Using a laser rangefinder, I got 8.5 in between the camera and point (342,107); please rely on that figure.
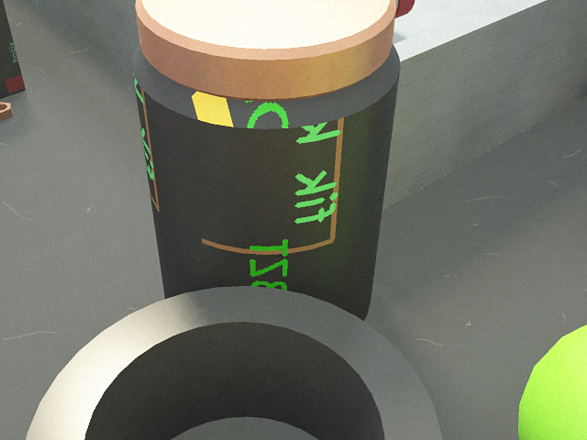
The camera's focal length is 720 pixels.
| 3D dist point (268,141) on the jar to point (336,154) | 0.9 in |
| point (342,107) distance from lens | 8.5 in |
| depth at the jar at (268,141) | 8.4 in |
